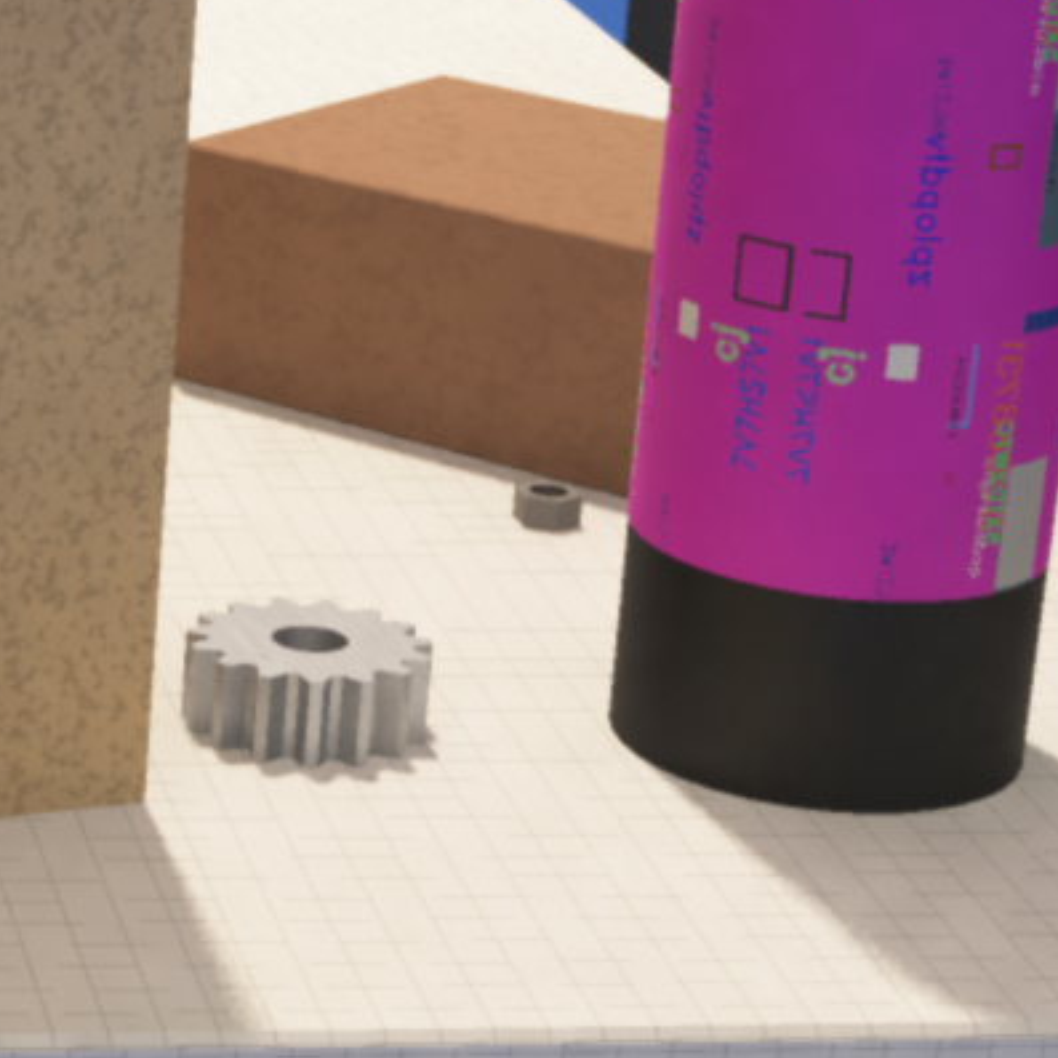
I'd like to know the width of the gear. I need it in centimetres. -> 4
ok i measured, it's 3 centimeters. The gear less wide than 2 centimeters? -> no
